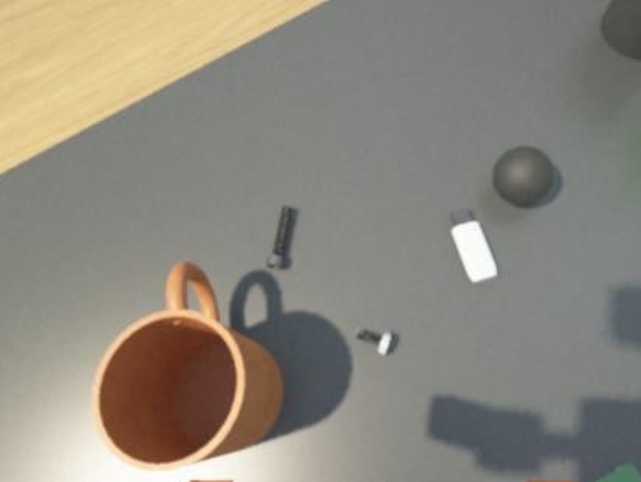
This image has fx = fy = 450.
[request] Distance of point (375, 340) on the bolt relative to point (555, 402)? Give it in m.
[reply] It's about 0.115 m.
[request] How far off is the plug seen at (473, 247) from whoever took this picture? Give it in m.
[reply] 0.298 m.
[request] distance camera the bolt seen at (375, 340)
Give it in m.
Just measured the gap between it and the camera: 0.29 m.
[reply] You said it's 0.29 m.
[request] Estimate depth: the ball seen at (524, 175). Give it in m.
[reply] That's 0.287 m.
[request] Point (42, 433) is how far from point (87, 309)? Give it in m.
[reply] 0.082 m
